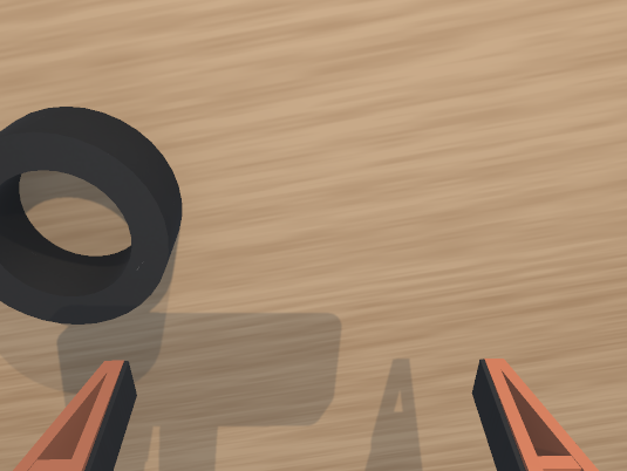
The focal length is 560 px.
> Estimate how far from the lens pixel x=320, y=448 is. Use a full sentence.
In camera coordinates, pixel x=320, y=448 has a depth of 188 mm.
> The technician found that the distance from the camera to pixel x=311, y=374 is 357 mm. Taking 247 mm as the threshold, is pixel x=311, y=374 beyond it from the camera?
Yes.
